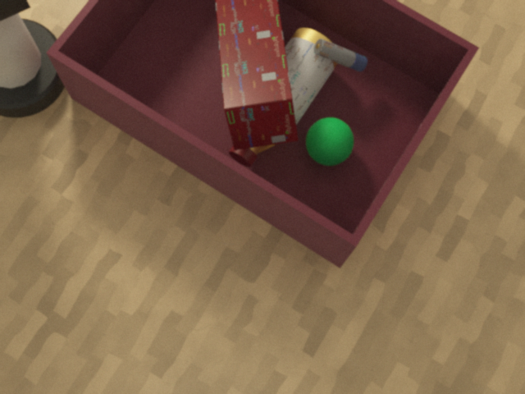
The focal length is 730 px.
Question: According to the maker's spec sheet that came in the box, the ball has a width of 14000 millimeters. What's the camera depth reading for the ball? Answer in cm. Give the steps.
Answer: 14000 millimeters can't be right, so I'll go by the picture.
True size ≈ 5.3 cm
Edges: (308, 131), (350, 152)
Size in pixels = √((350 − 308)² + (152 − 131)²) = 47 px
Depth = focal length × true size ÷ size in pixels = 730 × 5.3 ÷ 47 = 82.3 cm
